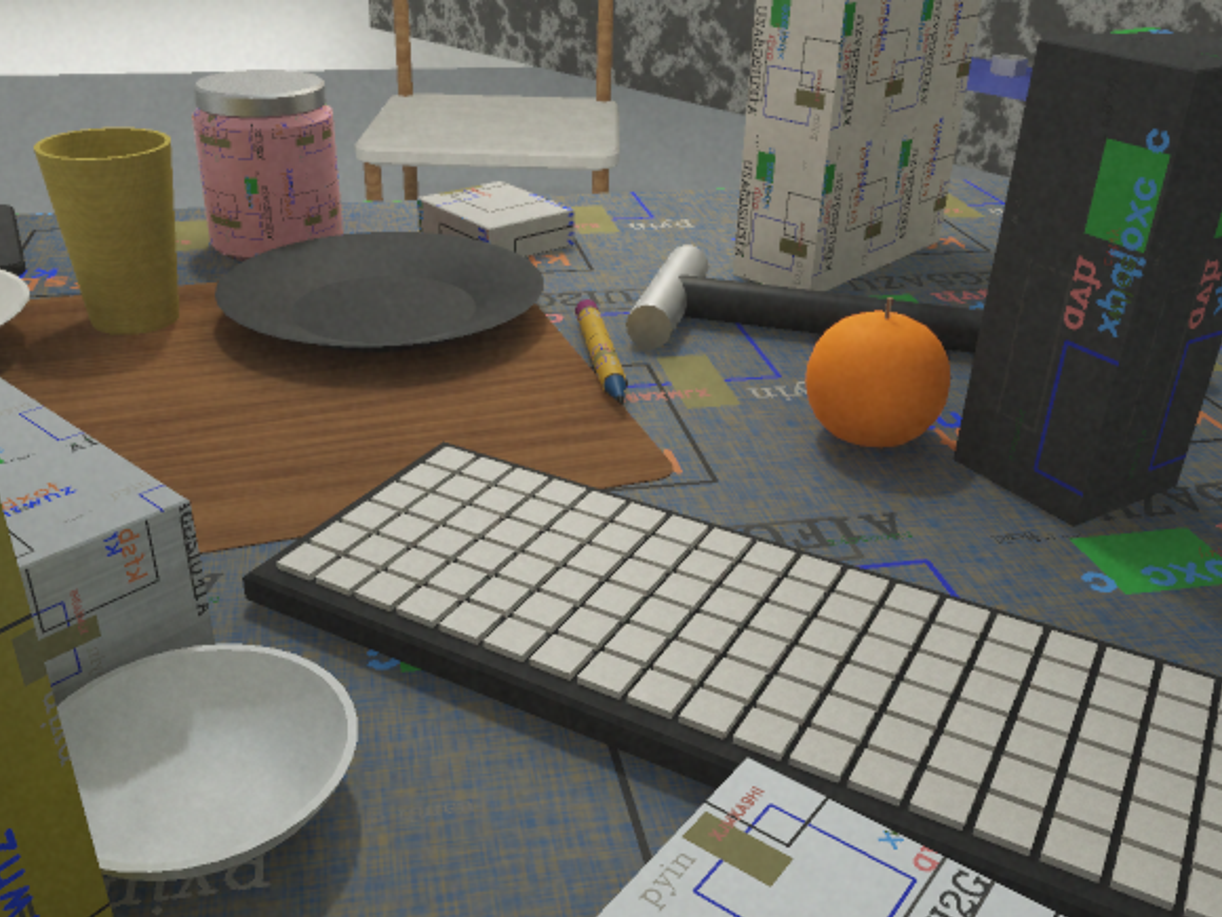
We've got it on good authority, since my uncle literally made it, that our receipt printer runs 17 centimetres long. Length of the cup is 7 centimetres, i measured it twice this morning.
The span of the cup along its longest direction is 7 centimetres.
